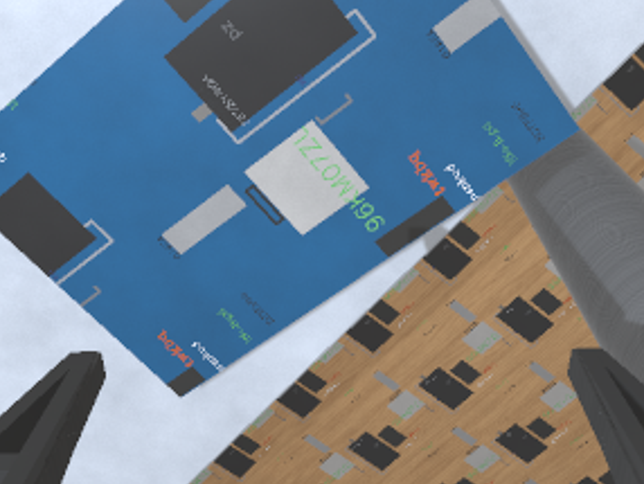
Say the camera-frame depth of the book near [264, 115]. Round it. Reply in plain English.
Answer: Somewhere near 27 cm.
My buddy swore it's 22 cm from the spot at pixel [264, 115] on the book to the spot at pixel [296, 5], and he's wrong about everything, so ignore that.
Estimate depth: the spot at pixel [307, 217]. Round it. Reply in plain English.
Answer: That's 29 cm.
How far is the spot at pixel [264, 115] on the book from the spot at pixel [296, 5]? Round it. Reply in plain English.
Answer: Straight line: 5 cm.
